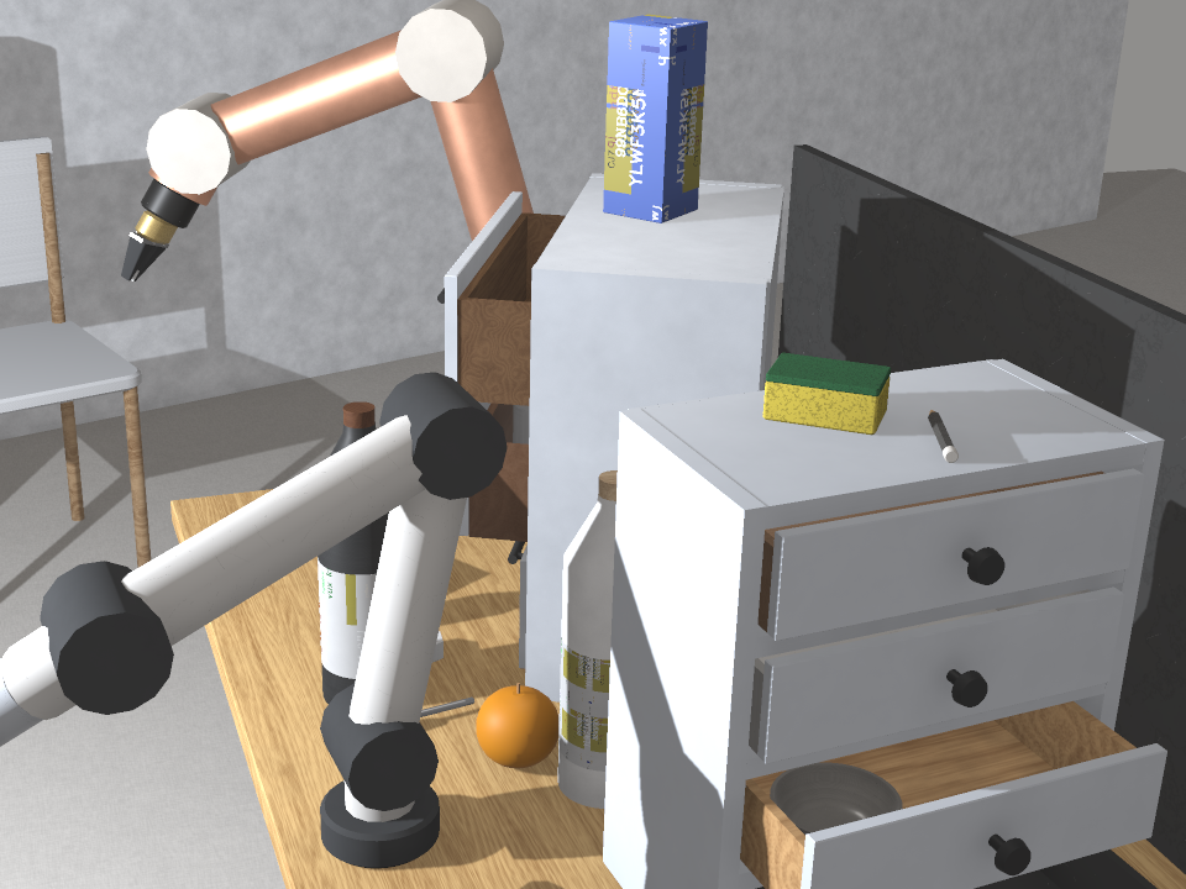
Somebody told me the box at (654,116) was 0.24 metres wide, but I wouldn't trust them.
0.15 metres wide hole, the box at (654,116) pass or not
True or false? True
